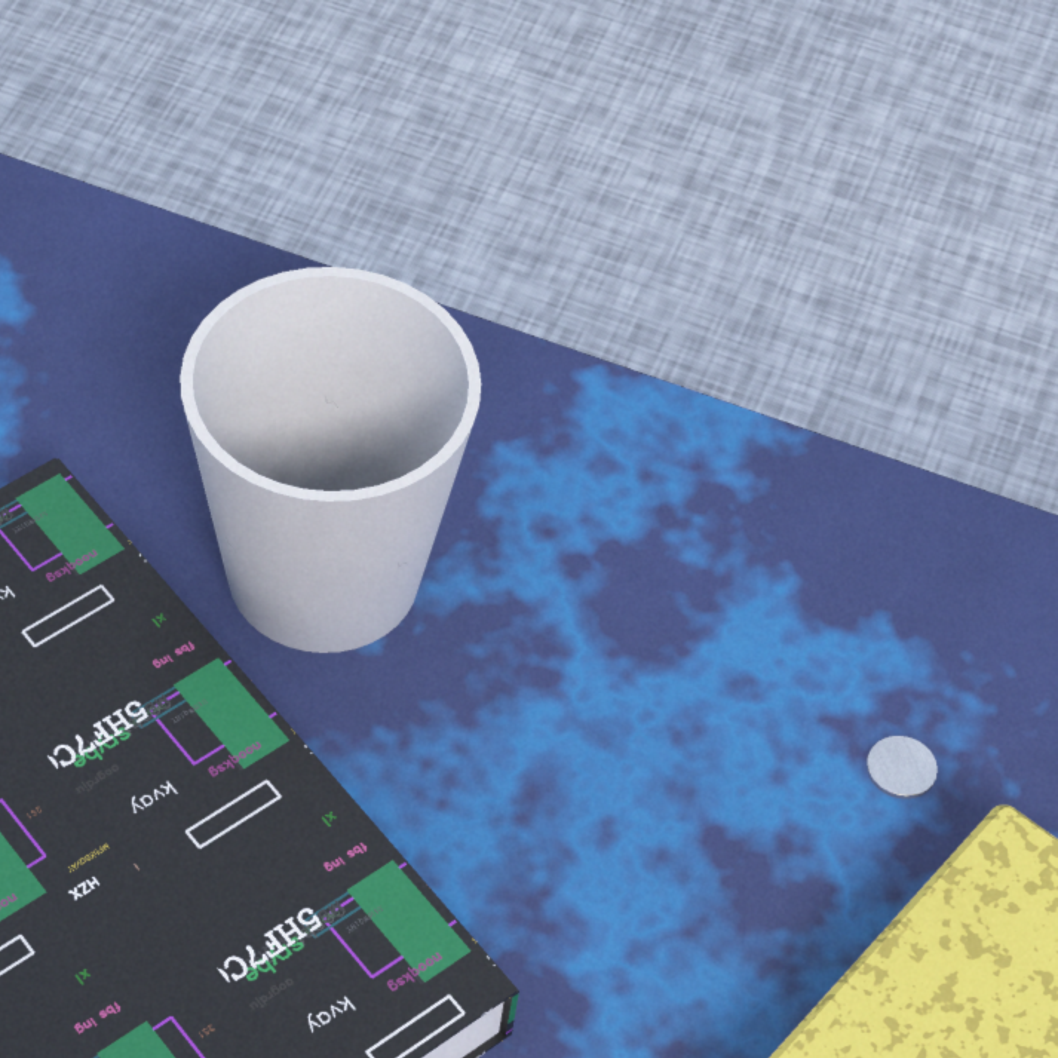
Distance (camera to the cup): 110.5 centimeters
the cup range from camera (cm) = 110.5
